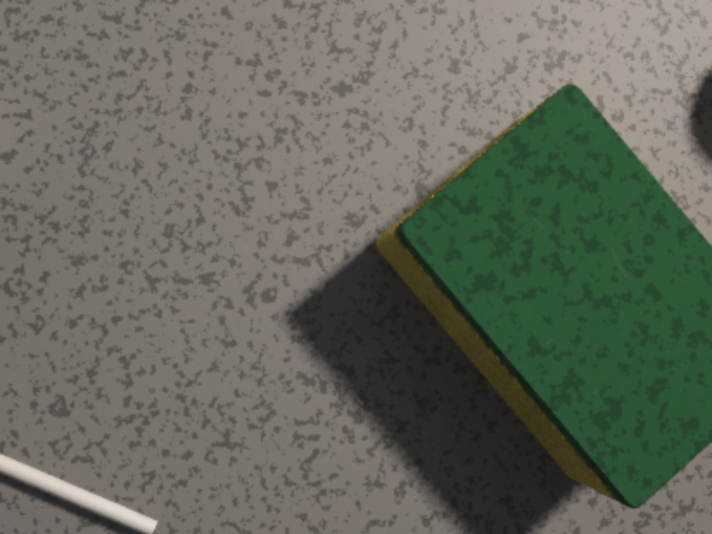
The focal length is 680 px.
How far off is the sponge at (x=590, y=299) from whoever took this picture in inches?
about 8.7 inches
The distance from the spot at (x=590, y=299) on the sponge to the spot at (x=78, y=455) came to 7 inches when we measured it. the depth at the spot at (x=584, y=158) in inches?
about 8.8 inches
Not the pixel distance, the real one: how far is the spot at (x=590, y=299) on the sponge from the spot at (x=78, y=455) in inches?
7 inches
